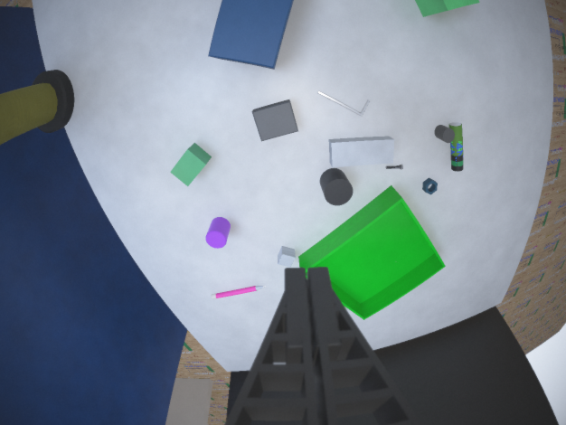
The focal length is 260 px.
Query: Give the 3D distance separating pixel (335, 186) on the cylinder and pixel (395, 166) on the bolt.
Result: approximately 9.1 centimeters
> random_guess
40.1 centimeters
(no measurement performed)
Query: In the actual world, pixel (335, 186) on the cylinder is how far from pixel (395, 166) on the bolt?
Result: approximately 9.1 centimeters
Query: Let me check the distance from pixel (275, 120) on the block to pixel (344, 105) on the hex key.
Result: approximately 8.2 centimeters
